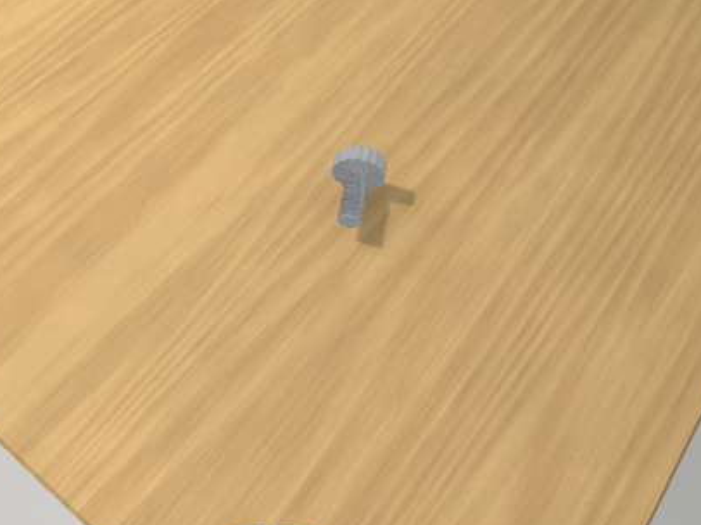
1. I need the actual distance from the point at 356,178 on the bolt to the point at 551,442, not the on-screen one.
about 15.7 centimeters
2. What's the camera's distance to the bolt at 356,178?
about 36 centimeters
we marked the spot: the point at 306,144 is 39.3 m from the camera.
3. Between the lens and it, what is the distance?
About 39.3 centimeters, going by the photo. Is 39.3 m a typo?
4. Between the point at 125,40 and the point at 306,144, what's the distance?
about 13.9 centimeters
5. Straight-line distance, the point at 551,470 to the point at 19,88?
about 35.5 centimeters
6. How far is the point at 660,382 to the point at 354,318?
about 14.7 centimeters
